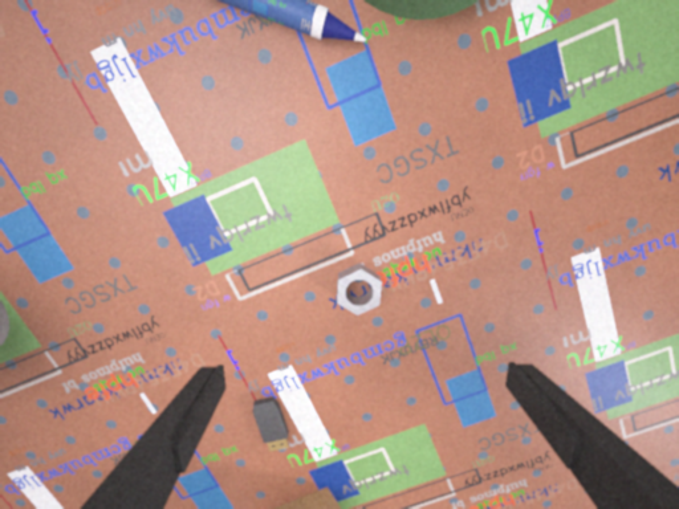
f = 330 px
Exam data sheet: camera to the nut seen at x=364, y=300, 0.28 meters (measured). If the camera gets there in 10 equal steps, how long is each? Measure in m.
0.028 m.
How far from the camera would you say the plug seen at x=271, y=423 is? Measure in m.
0.31 m.
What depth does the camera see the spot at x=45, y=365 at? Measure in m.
0.3 m.
